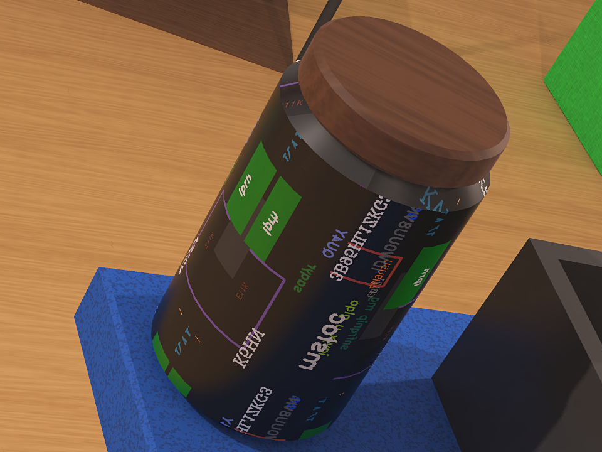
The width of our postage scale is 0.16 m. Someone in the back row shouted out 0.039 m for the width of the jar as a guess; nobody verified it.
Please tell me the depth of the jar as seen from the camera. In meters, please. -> 0.482
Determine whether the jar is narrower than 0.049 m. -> No.
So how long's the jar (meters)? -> 0.145
